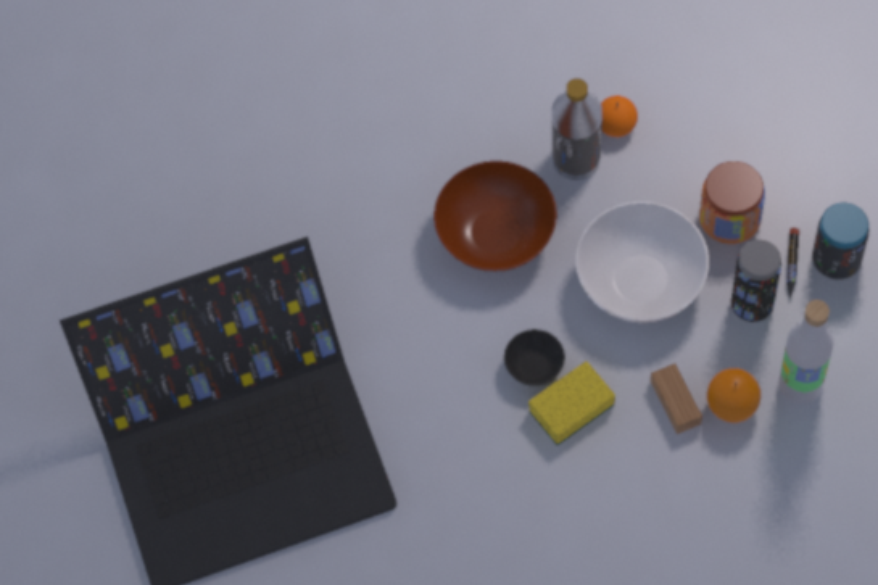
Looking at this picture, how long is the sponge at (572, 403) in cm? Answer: 10 cm
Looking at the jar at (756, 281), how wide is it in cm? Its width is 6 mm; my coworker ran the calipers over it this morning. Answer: That 6 mm doesn't fit this picture. I'd estimate 6 cm.
